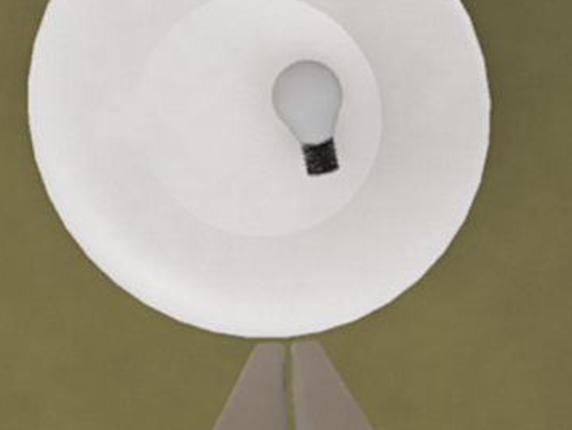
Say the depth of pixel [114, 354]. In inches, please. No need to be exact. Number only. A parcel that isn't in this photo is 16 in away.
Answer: 12
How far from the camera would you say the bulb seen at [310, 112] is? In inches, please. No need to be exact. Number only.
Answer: 9
